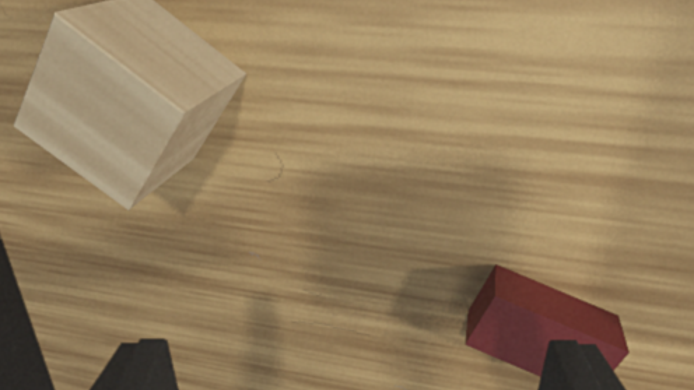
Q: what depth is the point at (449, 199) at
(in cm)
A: 16.6 cm
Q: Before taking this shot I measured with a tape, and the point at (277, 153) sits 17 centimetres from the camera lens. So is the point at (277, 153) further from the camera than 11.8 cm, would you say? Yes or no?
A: Yes
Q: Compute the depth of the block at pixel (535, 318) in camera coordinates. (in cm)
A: 15.4 cm
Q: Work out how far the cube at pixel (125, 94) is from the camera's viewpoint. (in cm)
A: 13.1 cm
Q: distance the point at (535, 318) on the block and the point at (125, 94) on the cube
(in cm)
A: 12.5 cm
